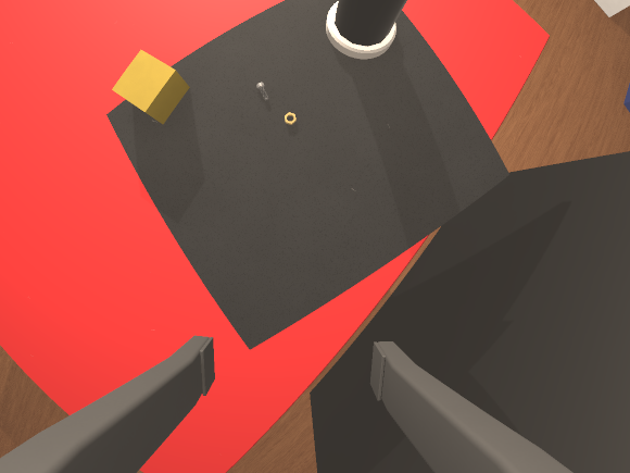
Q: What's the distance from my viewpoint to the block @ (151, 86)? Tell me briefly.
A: Looks like 33 cm.
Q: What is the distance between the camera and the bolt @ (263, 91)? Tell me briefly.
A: Somewhere near 38.8 cm.
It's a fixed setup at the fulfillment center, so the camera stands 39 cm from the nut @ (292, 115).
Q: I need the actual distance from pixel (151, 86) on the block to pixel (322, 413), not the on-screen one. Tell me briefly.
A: It comes to 98 cm.
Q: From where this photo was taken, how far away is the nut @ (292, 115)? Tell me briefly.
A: I'll go with the given 39 cm.
